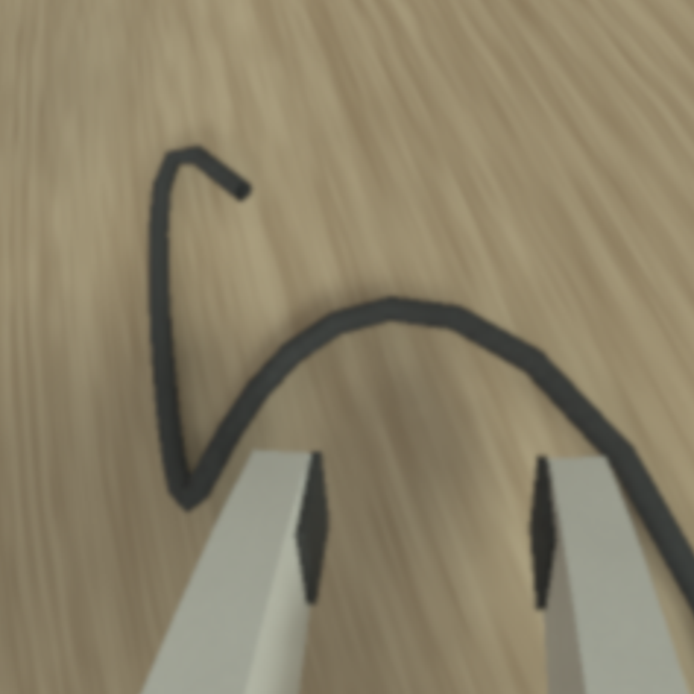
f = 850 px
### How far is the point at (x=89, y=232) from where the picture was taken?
19 cm

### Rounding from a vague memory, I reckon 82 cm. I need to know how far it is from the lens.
19 cm

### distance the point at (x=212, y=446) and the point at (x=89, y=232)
7 cm

